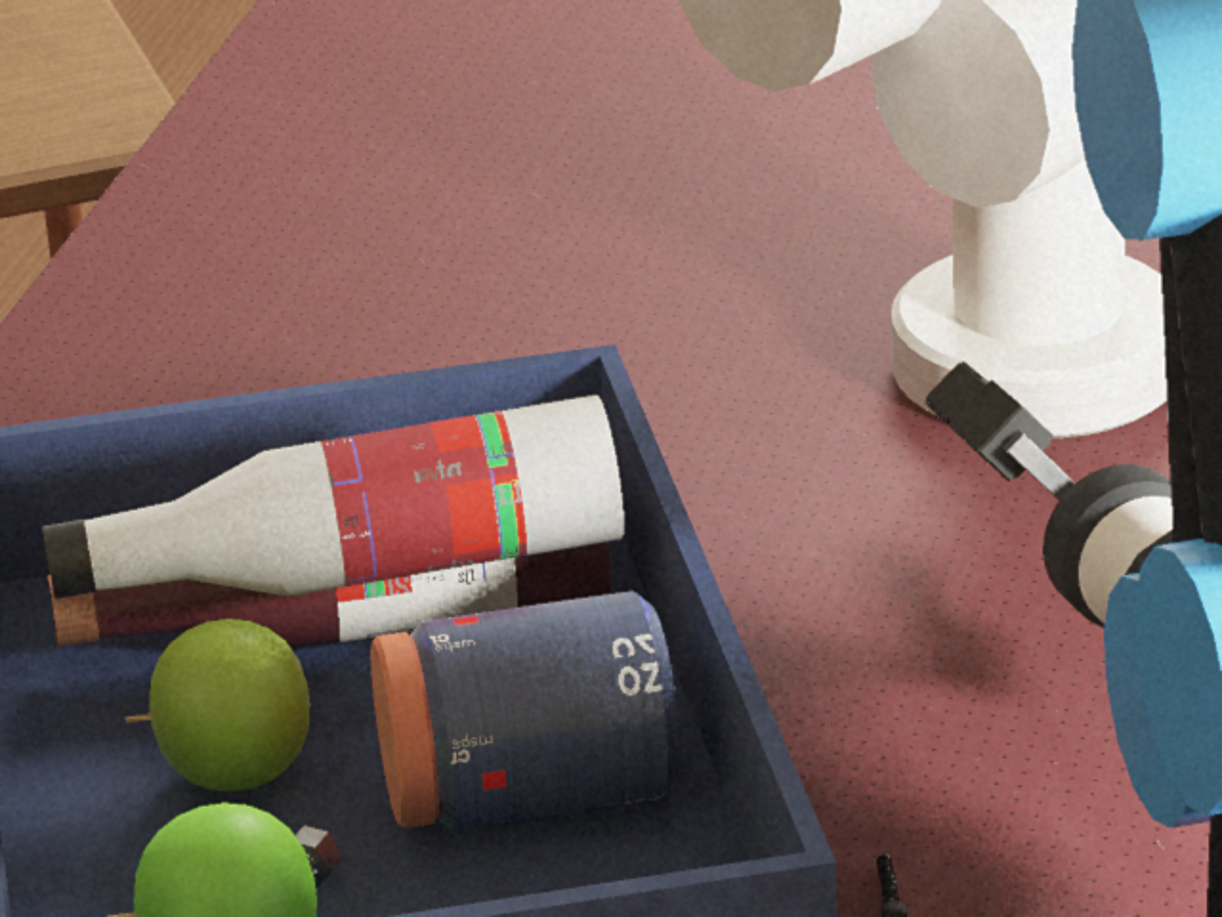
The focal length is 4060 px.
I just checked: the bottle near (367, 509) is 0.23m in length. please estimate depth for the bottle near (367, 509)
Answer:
1.62m
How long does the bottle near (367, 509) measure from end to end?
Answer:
0.23m
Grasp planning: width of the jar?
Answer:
0.08m
